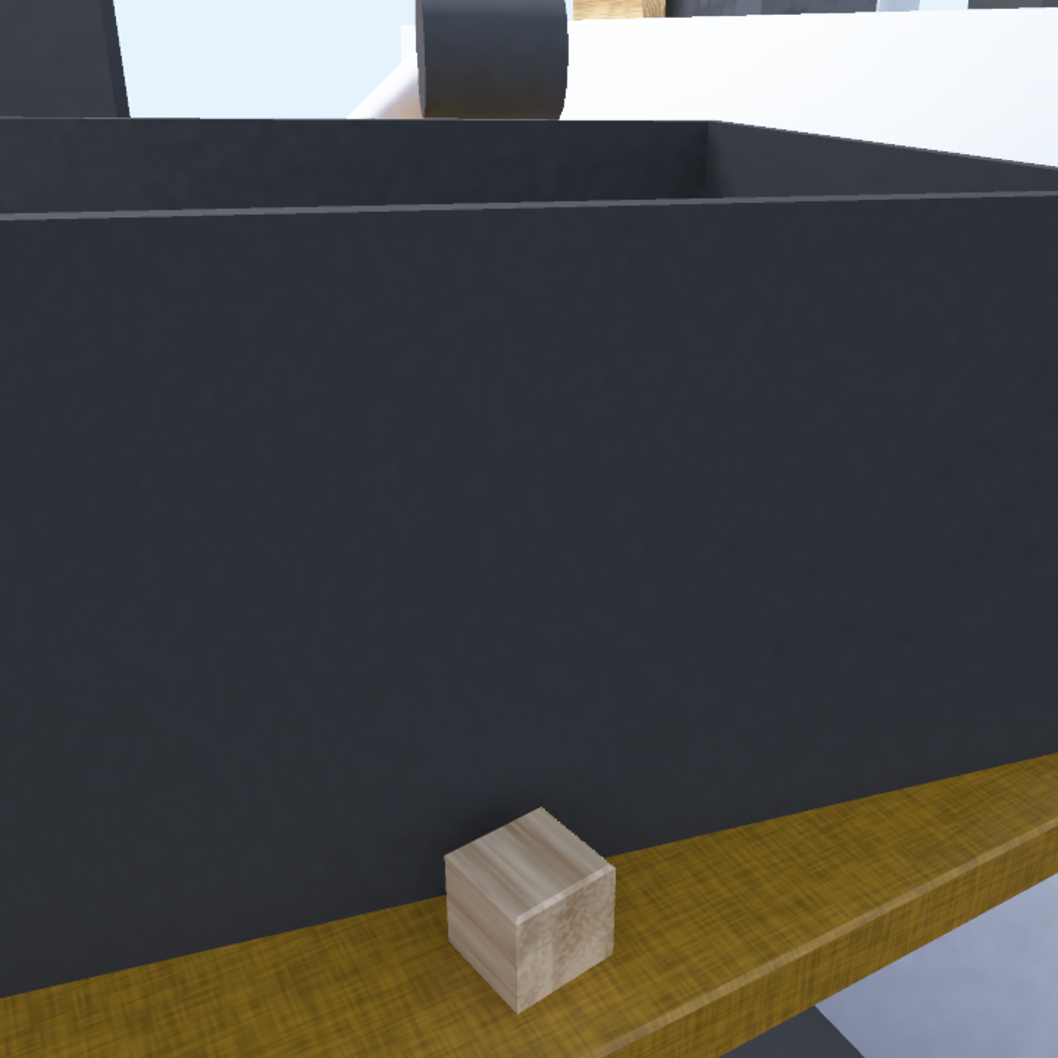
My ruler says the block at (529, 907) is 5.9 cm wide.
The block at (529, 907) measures 5.9 cm across.
